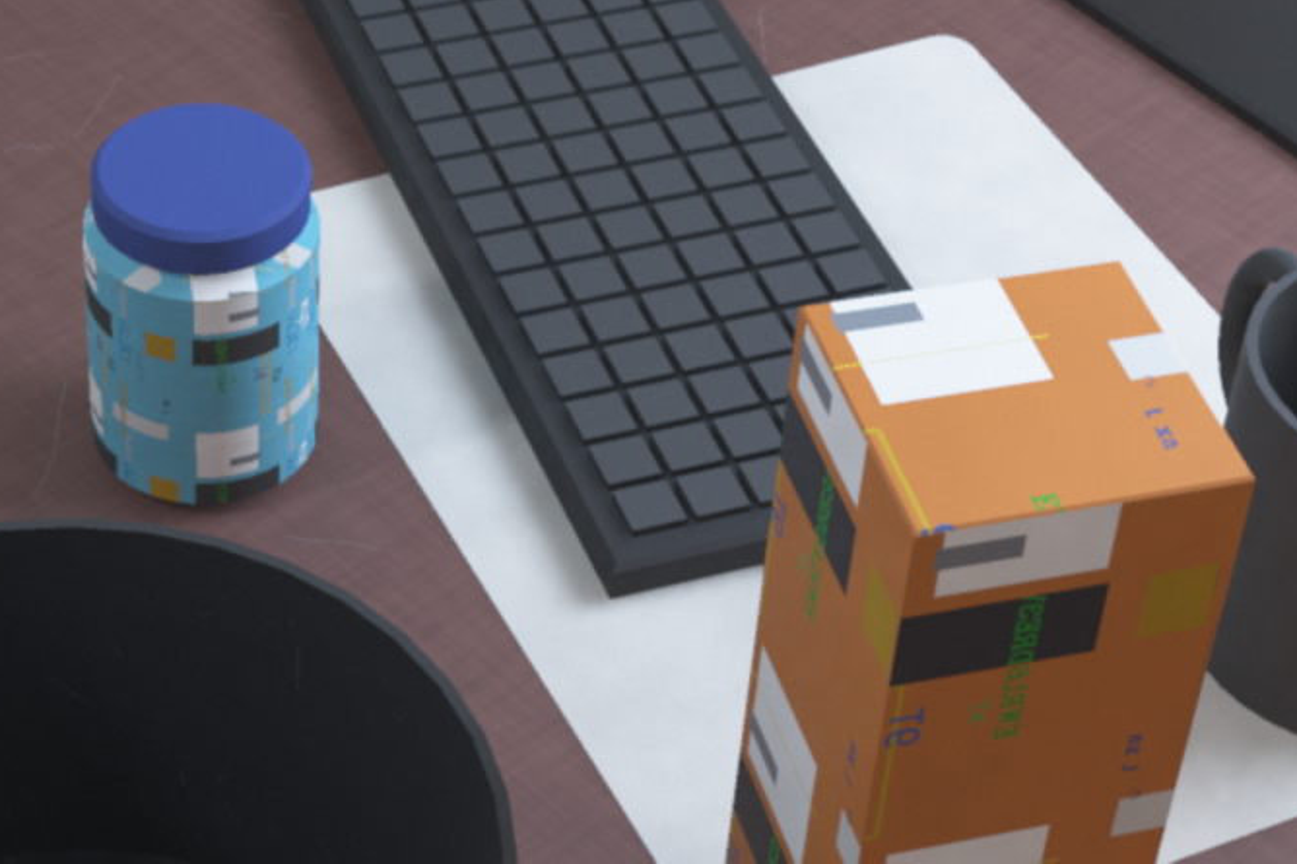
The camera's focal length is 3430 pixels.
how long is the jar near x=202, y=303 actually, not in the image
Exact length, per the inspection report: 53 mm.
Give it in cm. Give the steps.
Actual size = 5.3 cm (as stated)
No estimate is needed, so the answer is 5.3 cm.
